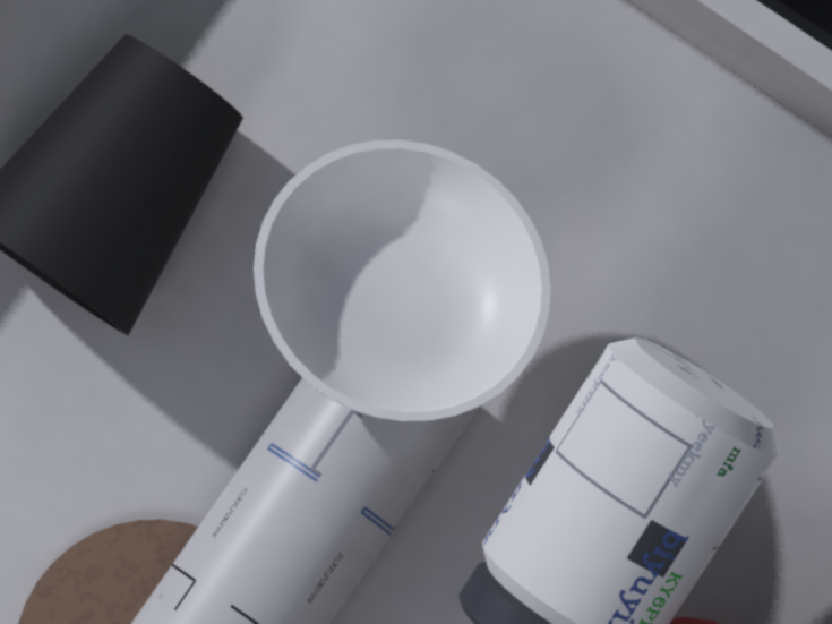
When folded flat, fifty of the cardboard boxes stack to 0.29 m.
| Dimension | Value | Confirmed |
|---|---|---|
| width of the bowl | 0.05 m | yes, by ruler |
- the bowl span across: 0.05 m
